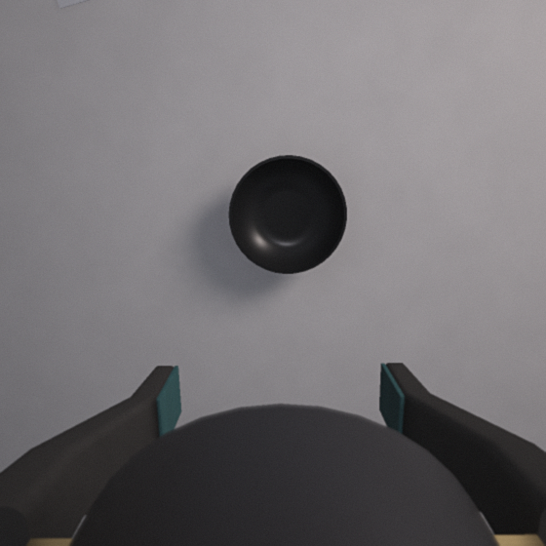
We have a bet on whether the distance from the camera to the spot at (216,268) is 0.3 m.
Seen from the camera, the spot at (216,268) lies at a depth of 0.465 m.
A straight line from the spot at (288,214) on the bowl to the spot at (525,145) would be 0.251 m long.
